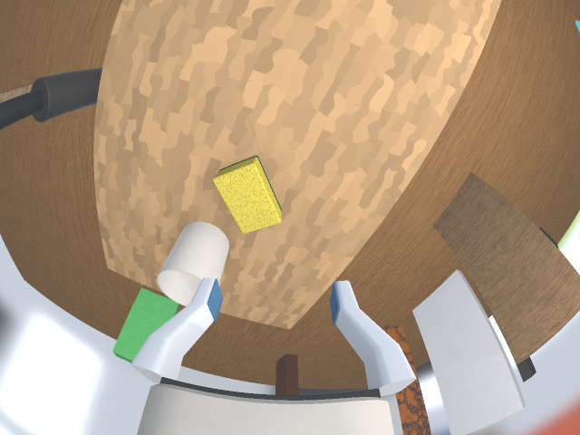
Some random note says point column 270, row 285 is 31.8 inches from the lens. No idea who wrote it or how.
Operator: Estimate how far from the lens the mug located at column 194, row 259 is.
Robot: 11.3 inches
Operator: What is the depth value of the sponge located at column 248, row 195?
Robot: 11.5 inches
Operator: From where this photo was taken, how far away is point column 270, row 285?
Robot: 17.6 inches
